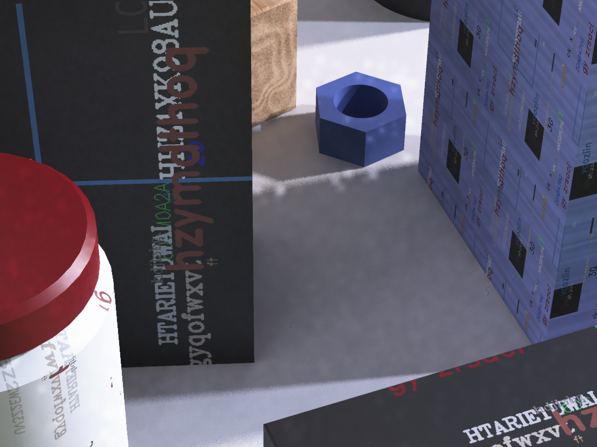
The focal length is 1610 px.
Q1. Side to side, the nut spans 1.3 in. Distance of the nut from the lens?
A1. 23.2 in

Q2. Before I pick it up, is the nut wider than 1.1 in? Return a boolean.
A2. true

